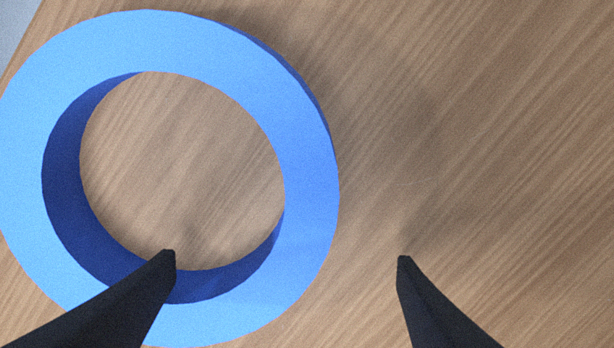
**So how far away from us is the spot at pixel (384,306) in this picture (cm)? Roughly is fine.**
18

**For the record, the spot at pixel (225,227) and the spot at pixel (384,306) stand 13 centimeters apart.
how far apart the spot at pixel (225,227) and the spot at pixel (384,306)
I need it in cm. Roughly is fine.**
13

